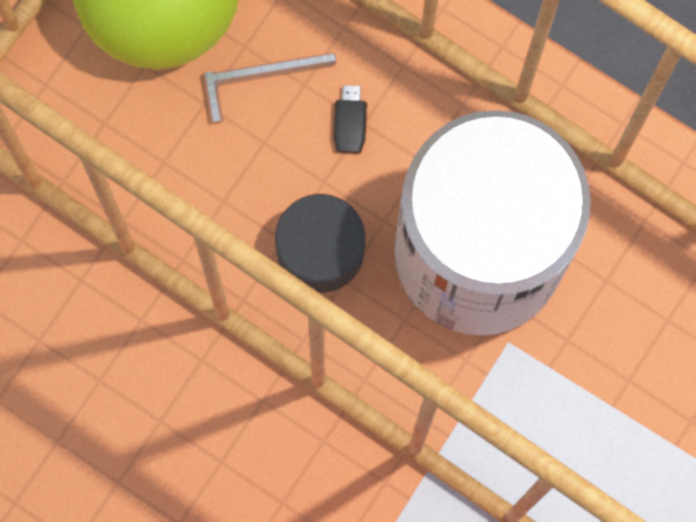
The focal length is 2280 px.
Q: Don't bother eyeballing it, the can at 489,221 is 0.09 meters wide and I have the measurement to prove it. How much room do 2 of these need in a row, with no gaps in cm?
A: 18 centimeters.
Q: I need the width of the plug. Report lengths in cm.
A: Roughly 1.7 centimeters.
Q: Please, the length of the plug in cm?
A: Roughly 3.8 centimeters.
